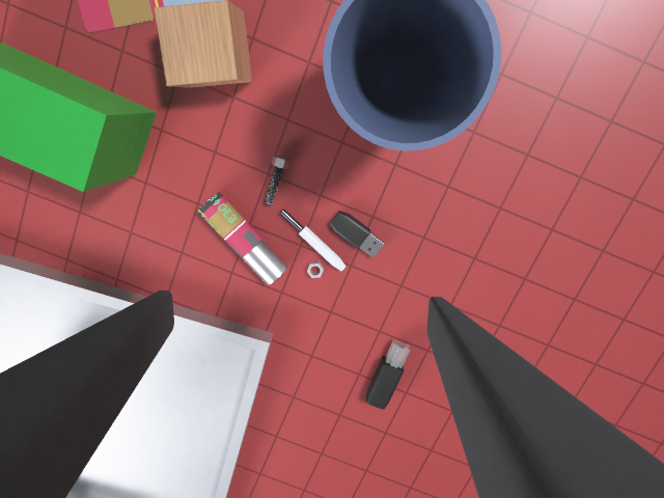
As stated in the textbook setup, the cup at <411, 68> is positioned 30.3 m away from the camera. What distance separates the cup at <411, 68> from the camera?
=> I think there's been a mix-up: it looks like 30.3 cm, not 30.3 m.
